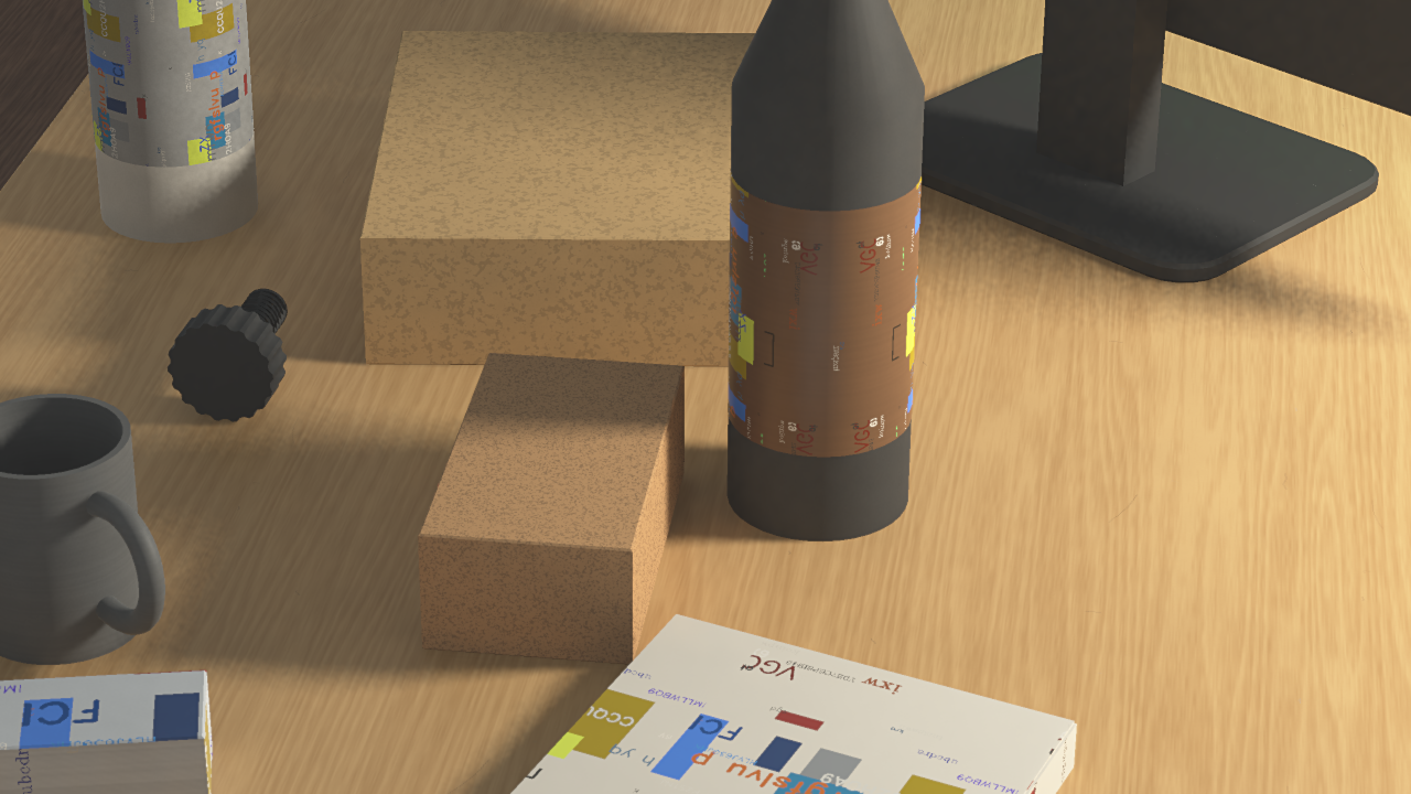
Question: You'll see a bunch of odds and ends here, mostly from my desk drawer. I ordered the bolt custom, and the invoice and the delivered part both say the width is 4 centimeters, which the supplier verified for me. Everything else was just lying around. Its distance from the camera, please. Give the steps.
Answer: Actual size = 4.0 cm (your figure)
Edges: (169, 353), (286, 356)
Size in the image = √((286 - 169)² + (356 - 353)²) = 117 px
Focal length ≈ 3450 px
Depth = focal length · actual size / size in the image = 3450 · 4.0 / 117 = 117.9 cm
